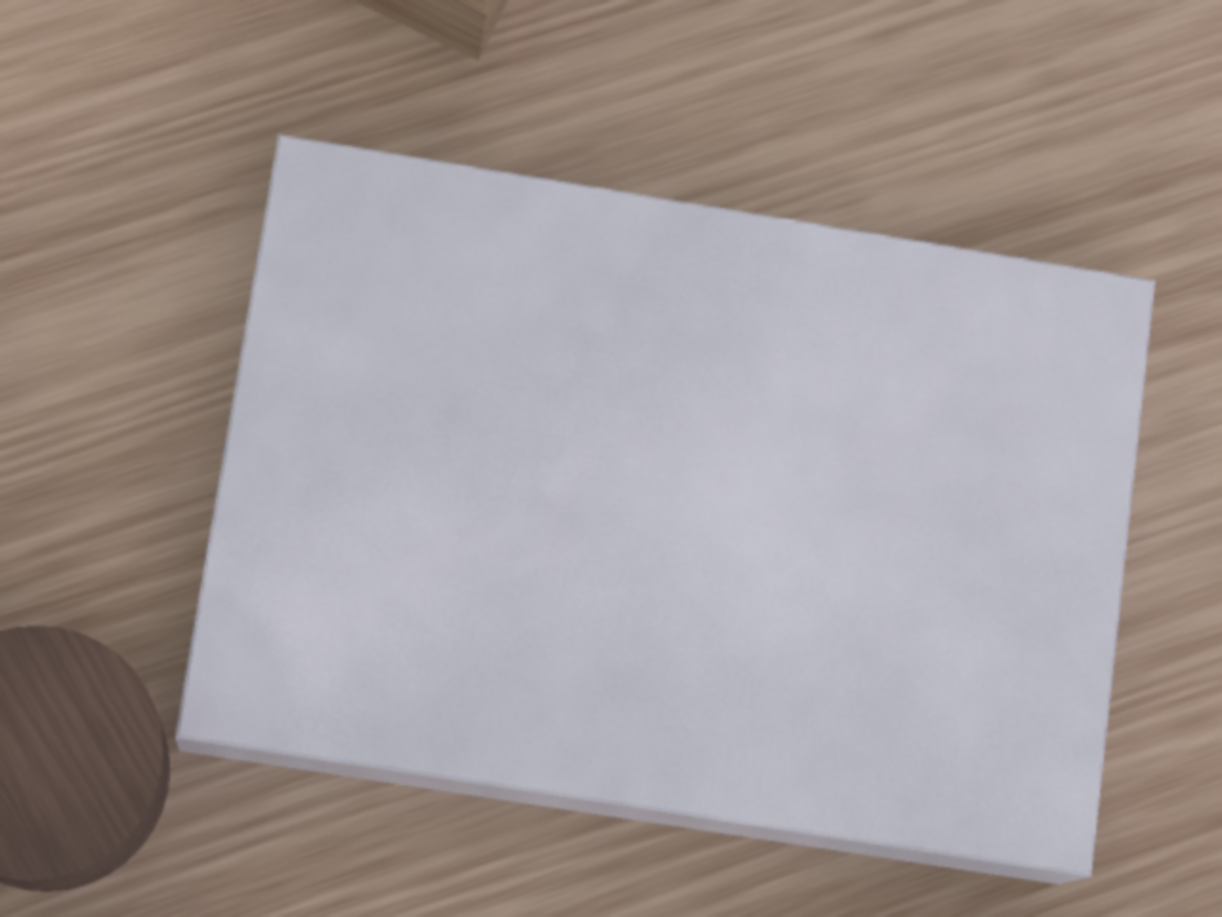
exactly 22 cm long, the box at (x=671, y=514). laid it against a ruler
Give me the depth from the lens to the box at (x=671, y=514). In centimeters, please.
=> 74.6 cm
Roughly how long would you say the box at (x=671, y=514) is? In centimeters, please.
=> 22 cm
